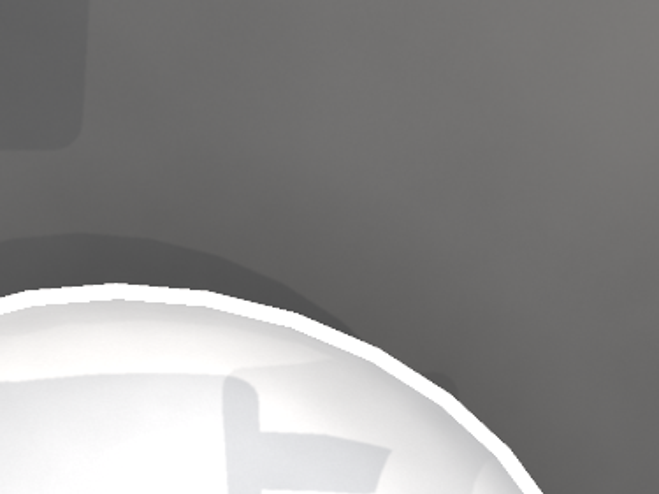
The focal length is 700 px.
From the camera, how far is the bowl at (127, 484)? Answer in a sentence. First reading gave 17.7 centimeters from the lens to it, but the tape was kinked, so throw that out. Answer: Relative to the camera, the bowl at (127, 484) sits at a depth of 18.7 centimeters.
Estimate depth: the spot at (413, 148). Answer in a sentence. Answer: The camera depth at the spot at (413, 148) is 15.9 centimeters.
